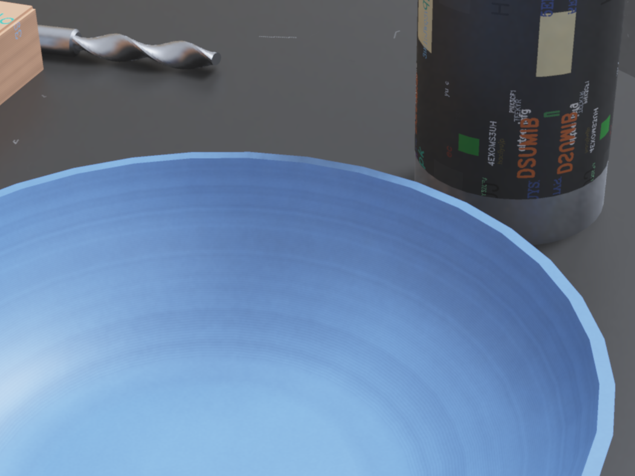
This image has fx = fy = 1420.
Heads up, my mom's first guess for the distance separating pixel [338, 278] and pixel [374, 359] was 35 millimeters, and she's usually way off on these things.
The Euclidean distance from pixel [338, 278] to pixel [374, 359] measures 24 millimeters.
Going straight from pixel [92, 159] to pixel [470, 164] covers 123 millimeters.
